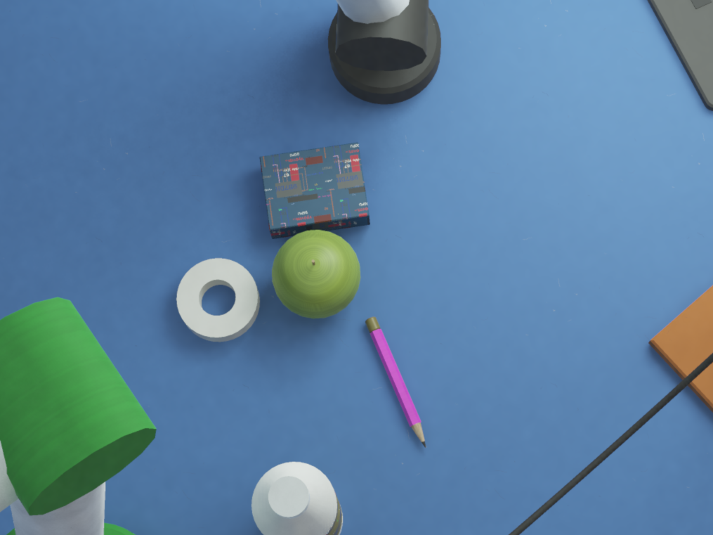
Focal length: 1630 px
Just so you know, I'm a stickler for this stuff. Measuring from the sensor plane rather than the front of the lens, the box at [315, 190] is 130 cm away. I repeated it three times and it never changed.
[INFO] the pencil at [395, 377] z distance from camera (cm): 128
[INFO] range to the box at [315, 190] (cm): 130
